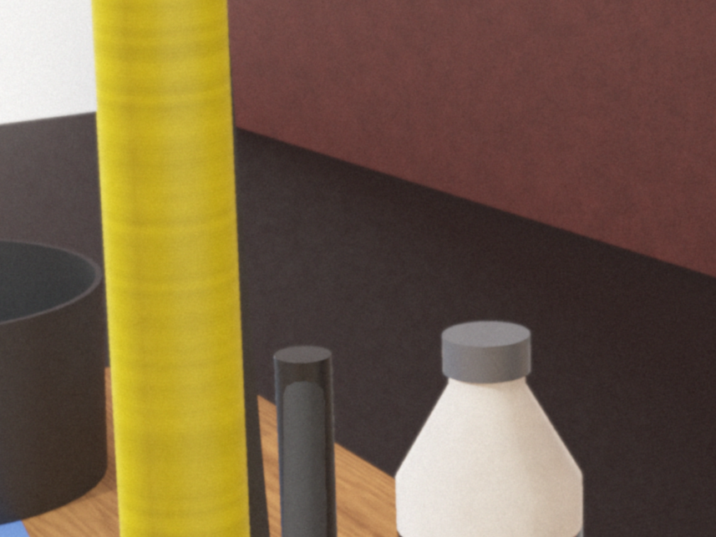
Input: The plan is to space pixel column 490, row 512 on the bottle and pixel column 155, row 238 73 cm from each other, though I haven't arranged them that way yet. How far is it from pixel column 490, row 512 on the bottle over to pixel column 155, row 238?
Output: Close to 68 cm.
